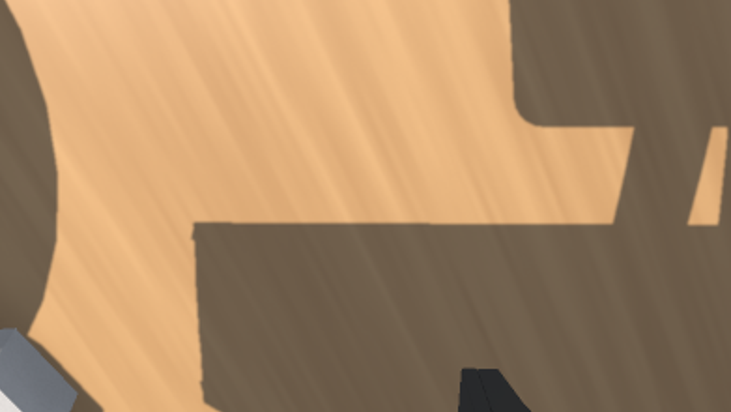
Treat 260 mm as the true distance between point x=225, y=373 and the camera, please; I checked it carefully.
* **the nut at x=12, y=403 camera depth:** 231 mm
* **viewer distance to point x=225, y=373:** 260 mm
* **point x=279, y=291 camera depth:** 250 mm
